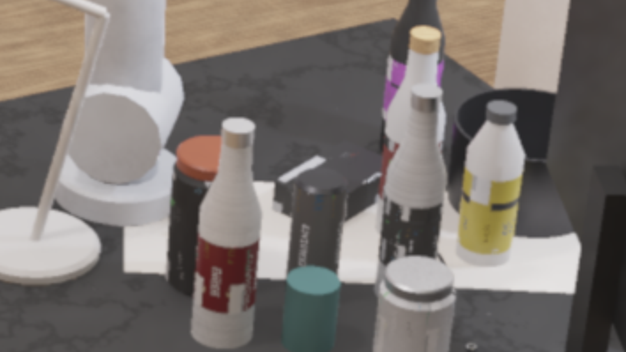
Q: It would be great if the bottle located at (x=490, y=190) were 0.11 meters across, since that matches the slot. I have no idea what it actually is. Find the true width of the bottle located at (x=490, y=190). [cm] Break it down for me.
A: Depth ≈ 301.9 cm
Edge pixels: (463, 180), (518, 187)
Size in pixels = √((518 − 463)² + (187 − 180)²) = 55 px
Focal length ≈ 2930 px
Physical size = depth × size in pixels / focal length = 301.9 × 55 / 2930 = 5.7 cm
